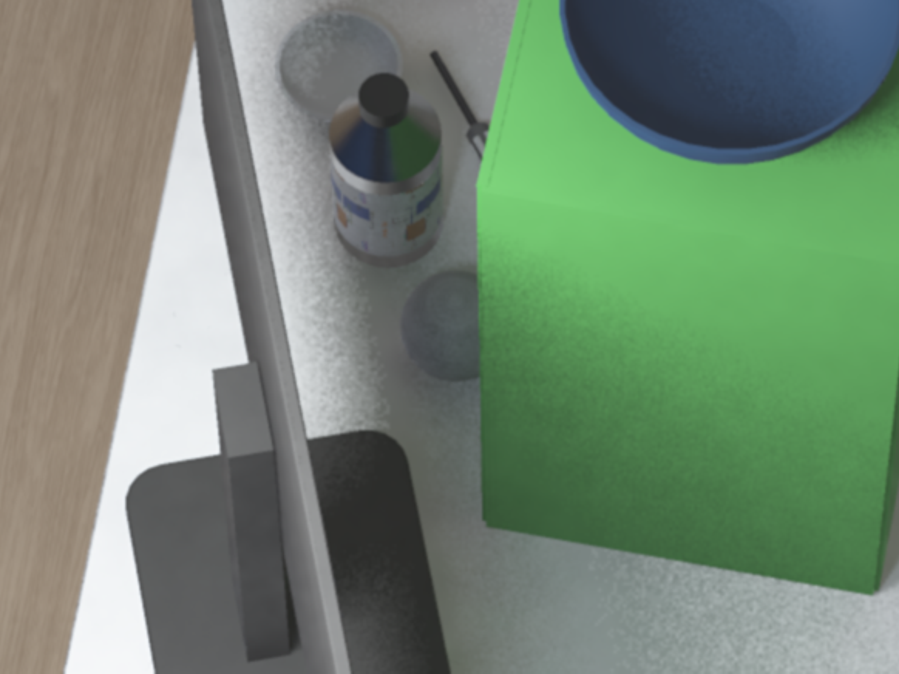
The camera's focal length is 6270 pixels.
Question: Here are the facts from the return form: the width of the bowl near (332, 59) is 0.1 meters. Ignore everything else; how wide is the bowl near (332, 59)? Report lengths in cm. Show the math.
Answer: True span ≈ 10.0 cm, as given
There's nothing to calculate: the width is 10.0 cm.
